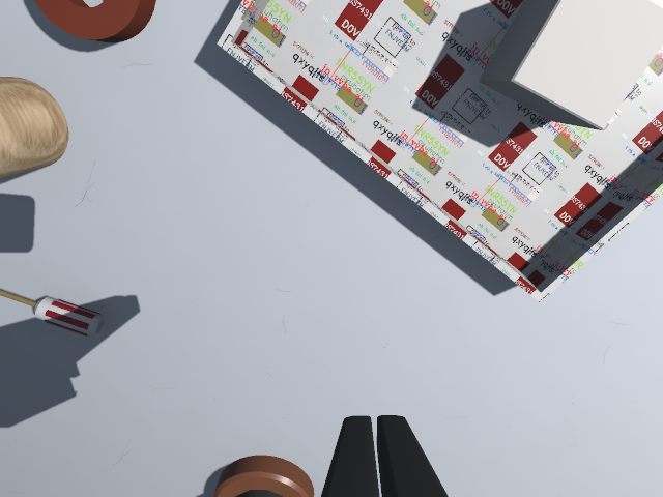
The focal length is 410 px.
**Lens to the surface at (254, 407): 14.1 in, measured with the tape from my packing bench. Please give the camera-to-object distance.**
14.1 in

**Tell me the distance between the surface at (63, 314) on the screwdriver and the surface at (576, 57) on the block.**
14.5 in

